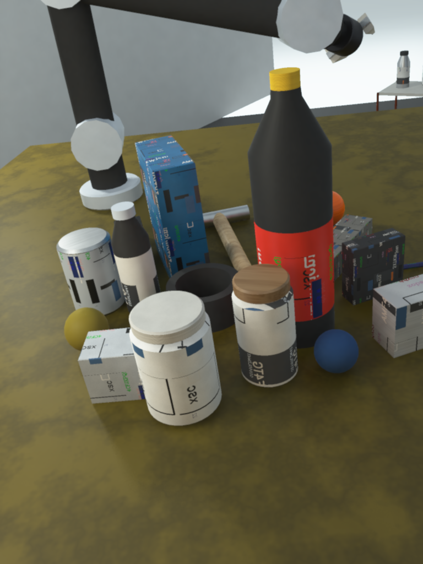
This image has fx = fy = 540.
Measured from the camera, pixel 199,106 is 484 centimeters away.
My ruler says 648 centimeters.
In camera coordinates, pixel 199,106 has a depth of 648 centimeters.
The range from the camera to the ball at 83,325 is 89 centimeters.
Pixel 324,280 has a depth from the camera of 82 centimeters.
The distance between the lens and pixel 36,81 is 473 centimeters.
